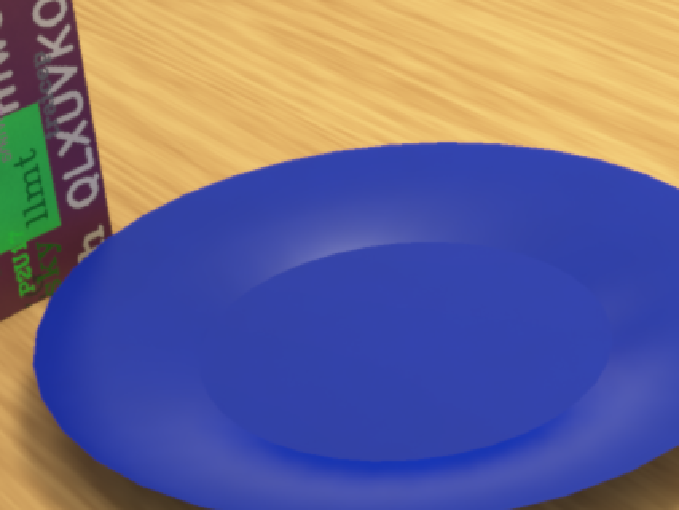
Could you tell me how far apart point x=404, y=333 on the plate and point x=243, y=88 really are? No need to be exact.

0.19 meters

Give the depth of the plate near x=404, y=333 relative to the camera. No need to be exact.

0.5 meters

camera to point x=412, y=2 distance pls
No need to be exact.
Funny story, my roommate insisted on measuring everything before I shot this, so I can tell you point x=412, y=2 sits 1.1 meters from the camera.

1.1 meters

